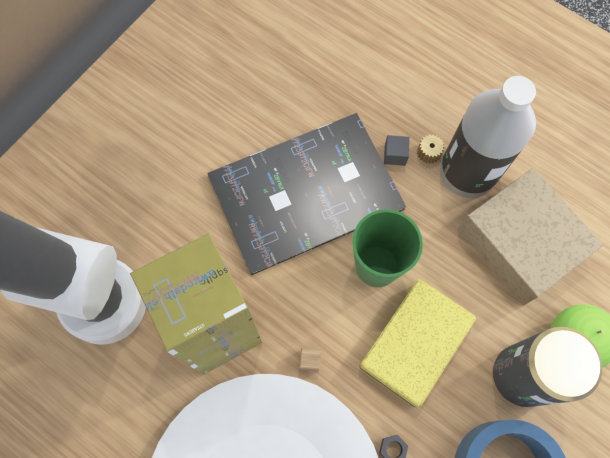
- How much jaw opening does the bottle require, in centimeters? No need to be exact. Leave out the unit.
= 7
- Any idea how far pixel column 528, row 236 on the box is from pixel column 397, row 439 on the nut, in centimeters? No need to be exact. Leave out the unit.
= 26
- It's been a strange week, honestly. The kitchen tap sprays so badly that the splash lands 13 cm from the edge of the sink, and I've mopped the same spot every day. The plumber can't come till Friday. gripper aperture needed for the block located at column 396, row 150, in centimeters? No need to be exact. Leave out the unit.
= 3
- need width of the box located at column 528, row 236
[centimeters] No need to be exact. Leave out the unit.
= 11
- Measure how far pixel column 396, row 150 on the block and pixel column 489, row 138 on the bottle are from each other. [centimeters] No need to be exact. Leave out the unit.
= 14
